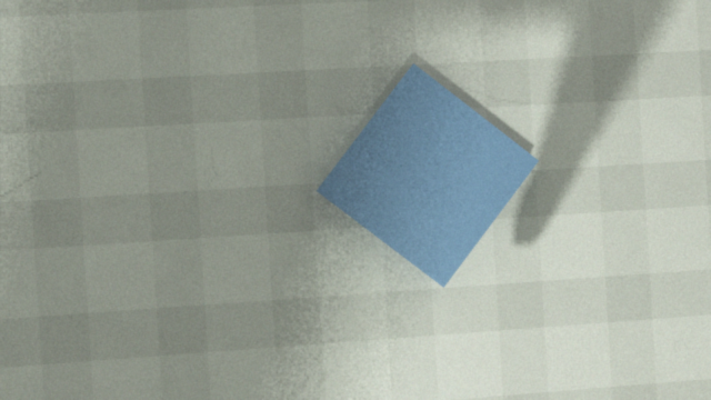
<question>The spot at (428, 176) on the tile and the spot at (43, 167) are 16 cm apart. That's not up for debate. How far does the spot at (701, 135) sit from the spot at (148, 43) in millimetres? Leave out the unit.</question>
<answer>244</answer>
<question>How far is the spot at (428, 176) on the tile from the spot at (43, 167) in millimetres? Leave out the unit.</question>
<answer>160</answer>
